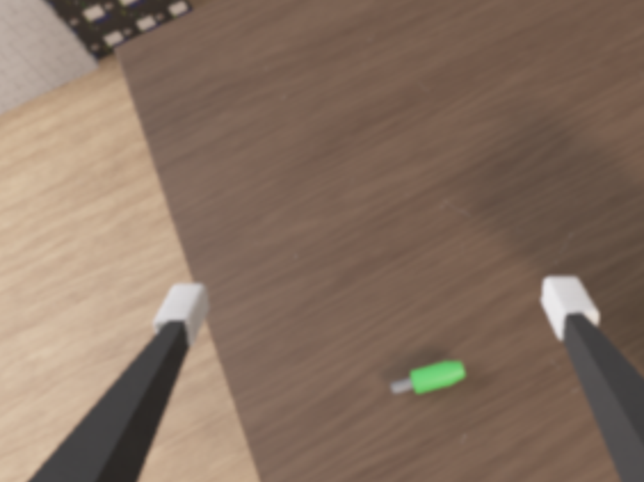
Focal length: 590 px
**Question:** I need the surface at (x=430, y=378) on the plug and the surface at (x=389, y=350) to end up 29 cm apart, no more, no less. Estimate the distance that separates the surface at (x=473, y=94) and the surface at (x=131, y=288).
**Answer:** About 92.5 cm.

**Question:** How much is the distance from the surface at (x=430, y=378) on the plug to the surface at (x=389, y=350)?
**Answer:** About 2.8 cm.

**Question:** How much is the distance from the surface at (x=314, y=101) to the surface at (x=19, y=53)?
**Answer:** About 116.7 cm.

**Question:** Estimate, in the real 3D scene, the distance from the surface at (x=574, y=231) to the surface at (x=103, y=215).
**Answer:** About 108.5 cm.

